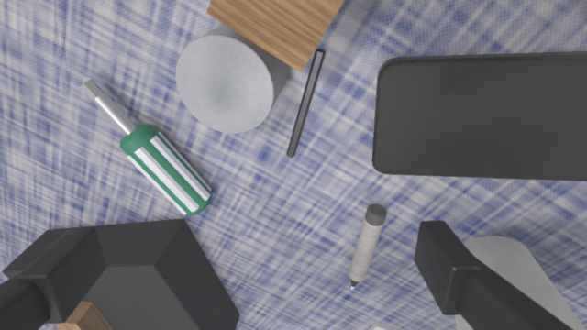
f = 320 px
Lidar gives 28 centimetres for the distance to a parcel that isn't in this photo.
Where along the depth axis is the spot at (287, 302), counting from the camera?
30.5 centimetres.

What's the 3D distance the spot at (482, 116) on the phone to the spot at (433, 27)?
5.2 centimetres.

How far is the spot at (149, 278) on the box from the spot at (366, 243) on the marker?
15.7 centimetres.

